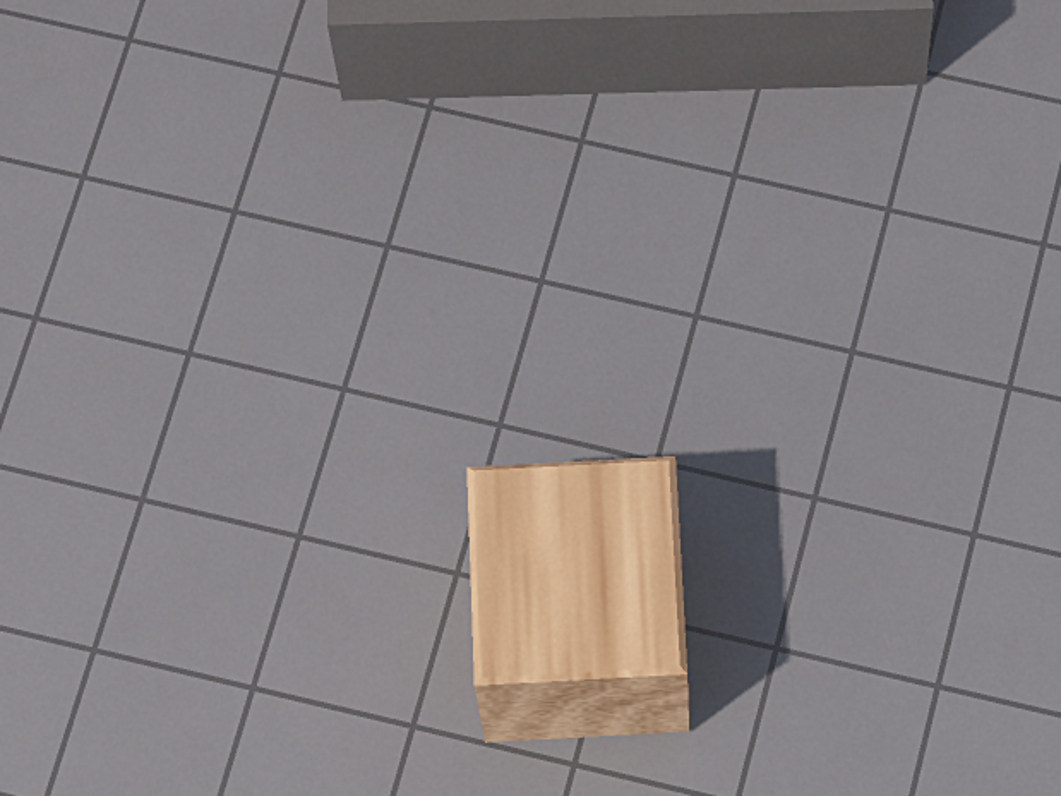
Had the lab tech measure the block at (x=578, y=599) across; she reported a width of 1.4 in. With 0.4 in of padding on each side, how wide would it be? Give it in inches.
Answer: 2.2 in.
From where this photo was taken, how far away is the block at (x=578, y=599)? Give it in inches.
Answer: ~27.2 in.
